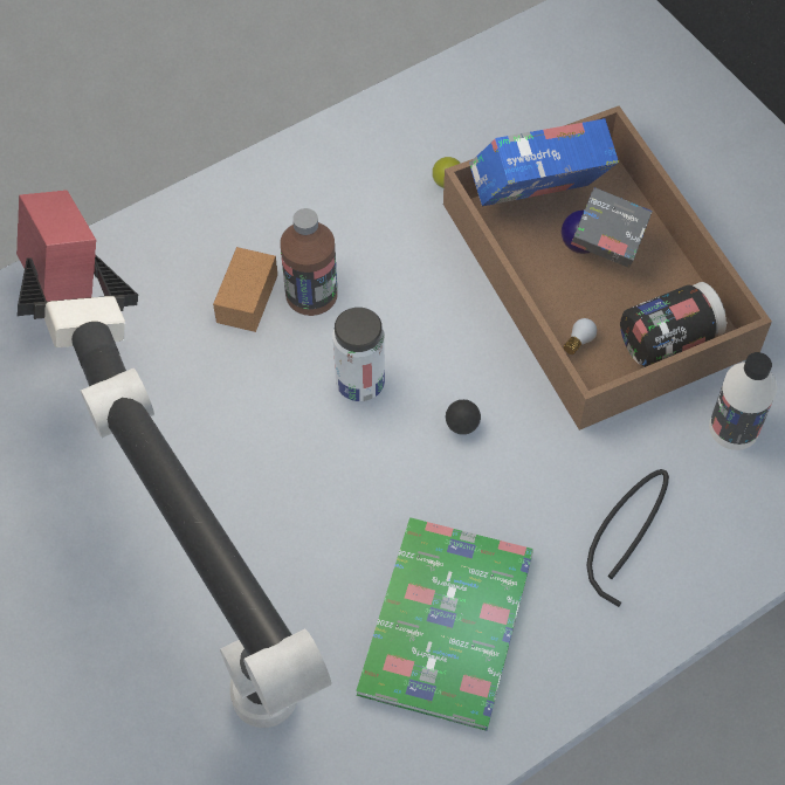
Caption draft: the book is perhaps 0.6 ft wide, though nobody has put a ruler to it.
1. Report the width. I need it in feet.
Approx. 0.5 ft
